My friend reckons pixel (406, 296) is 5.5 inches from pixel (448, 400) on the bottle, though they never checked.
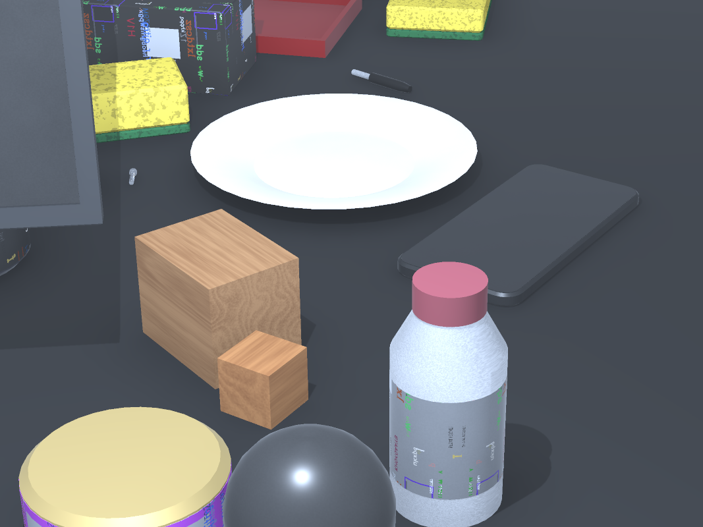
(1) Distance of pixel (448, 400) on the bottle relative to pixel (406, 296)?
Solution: 8.2 inches
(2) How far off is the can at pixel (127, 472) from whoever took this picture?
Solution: 24.1 inches
